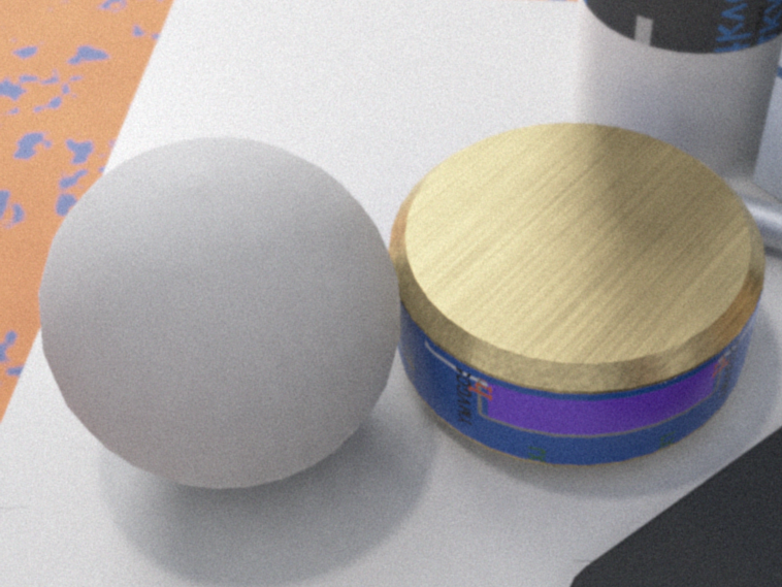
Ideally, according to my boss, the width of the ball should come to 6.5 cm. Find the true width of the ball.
The true width of the ball is 6.8 cm.
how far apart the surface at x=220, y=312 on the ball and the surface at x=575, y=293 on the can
Going straight from the surface at x=220, y=312 on the ball to the surface at x=575, y=293 on the can covers 7.7 cm.
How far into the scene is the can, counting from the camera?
Seen from the camera, the can lies at a depth of 24.8 cm.
